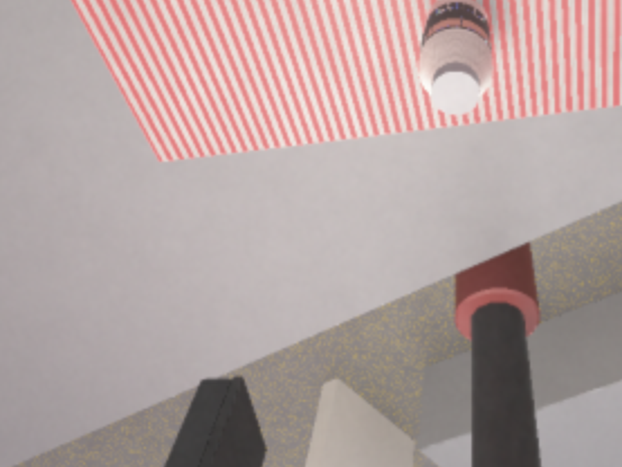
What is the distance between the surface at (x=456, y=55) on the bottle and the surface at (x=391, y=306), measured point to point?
136 centimeters
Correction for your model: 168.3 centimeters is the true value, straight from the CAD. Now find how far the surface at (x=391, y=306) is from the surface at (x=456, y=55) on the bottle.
168.3 centimeters
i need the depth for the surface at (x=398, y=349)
220.4 centimeters
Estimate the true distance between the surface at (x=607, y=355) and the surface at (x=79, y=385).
141.7 centimeters
